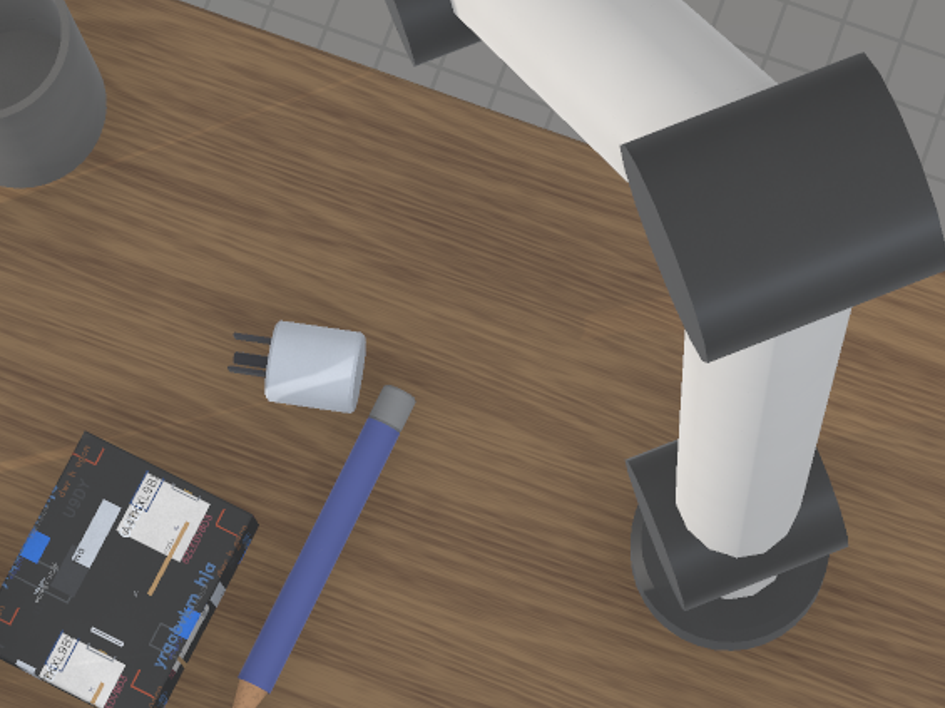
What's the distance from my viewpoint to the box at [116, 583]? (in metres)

1.52

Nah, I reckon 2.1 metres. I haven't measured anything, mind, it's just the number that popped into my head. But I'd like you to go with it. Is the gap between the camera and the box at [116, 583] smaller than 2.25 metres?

Yes.

